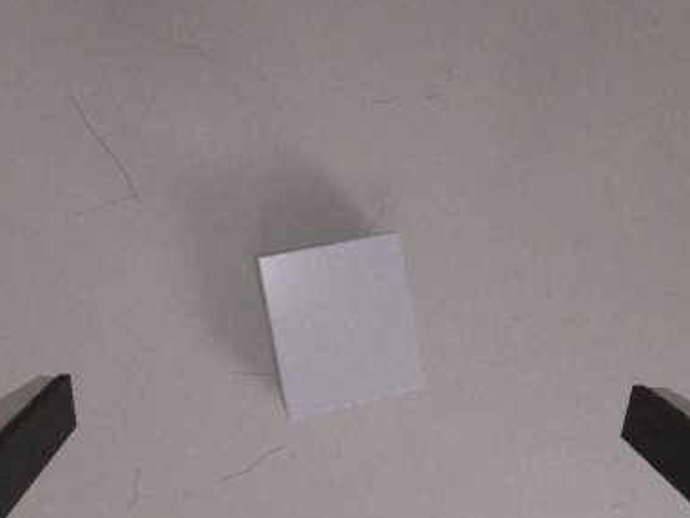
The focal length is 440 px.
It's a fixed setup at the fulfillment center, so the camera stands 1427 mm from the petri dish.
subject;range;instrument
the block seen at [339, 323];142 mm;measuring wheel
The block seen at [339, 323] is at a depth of 142 mm.
